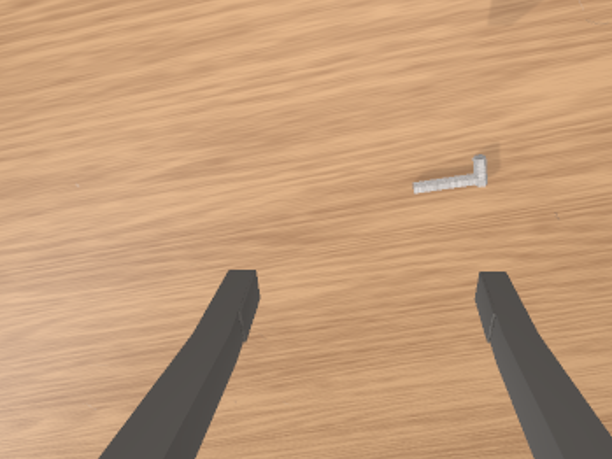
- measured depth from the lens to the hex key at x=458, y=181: 7.1 inches
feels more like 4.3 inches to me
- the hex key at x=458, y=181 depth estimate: 7.1 inches
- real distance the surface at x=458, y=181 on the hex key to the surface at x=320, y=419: 7.7 inches
